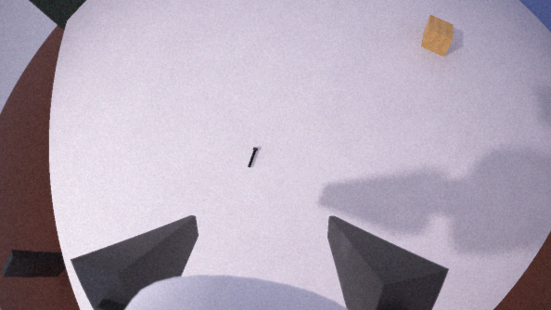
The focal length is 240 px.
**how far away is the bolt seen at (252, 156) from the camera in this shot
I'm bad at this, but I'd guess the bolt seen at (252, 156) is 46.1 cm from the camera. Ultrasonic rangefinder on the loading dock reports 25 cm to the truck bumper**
~21.8 cm

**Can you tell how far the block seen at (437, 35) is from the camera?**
~18.7 cm

